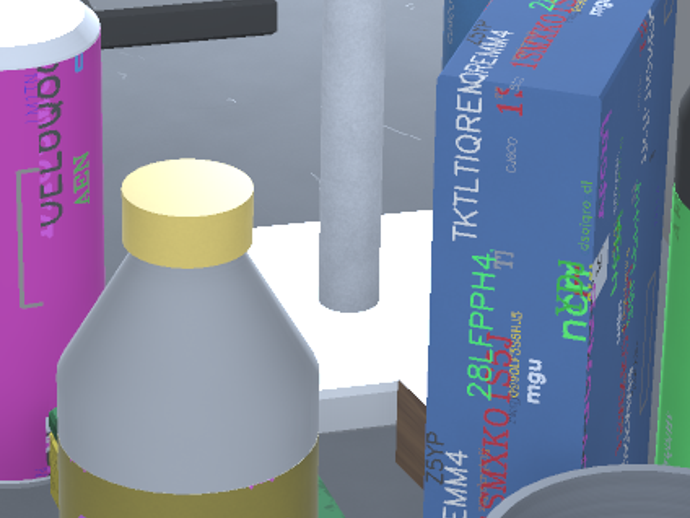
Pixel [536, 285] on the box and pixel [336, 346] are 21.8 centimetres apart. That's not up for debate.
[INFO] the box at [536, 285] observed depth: 72.4 centimetres
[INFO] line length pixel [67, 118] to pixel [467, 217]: 16.2 centimetres
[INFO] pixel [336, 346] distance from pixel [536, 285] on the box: 21.8 centimetres
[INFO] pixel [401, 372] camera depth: 92.5 centimetres
